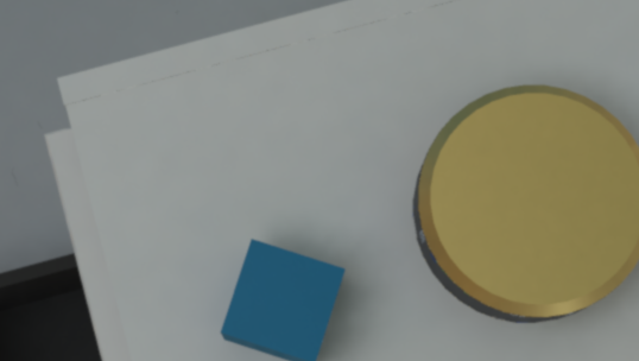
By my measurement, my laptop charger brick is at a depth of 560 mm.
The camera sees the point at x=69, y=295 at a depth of 1003 mm.
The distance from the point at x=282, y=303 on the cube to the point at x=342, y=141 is 78 mm.
